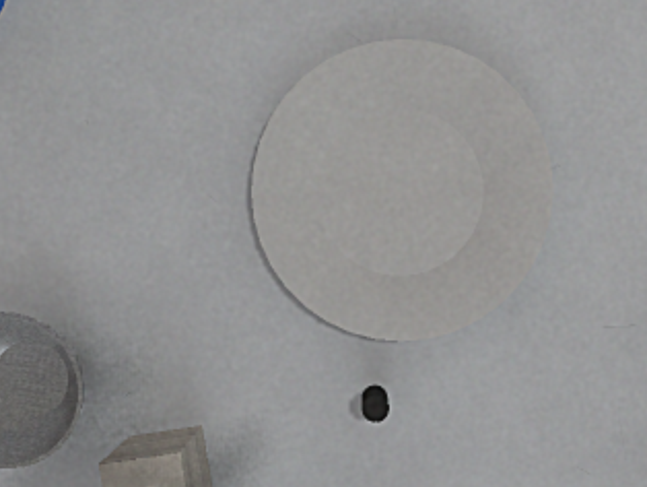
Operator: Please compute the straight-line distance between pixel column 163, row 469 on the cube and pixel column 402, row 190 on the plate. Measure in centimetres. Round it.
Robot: About 24 cm, straight-line.
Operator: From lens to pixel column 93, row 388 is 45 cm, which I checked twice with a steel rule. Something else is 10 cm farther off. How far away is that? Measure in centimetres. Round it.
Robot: Going by the figure you gave, it's 55 cm.
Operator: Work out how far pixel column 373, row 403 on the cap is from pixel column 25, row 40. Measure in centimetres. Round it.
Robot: I get 35 cm.
